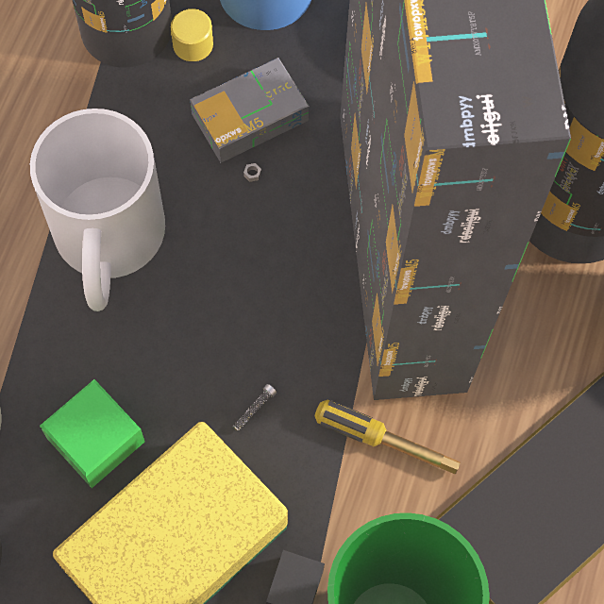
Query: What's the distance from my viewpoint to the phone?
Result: 78.3 centimeters
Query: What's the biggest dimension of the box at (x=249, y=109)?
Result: 6.5 centimeters
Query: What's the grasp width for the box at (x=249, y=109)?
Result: 4.4 centimeters
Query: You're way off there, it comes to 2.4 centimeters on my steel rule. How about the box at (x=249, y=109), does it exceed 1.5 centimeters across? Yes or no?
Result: Yes
